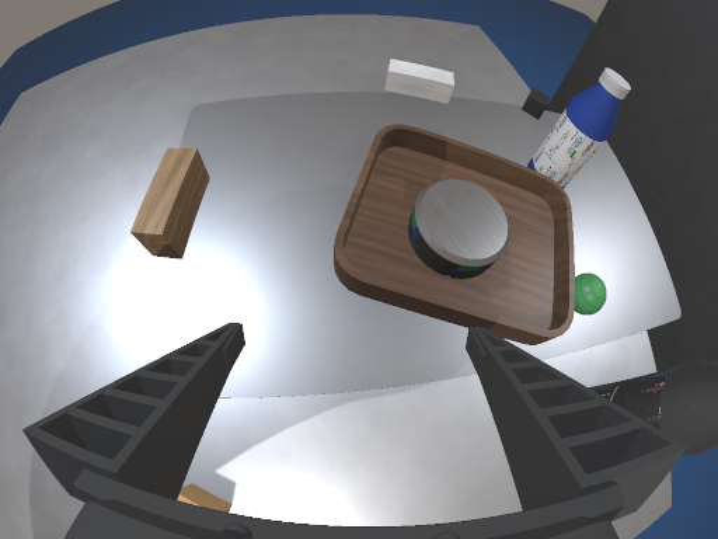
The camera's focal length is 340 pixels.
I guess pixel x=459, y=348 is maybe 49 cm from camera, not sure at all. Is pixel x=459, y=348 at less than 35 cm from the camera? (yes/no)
yes
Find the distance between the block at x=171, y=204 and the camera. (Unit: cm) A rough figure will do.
24 cm
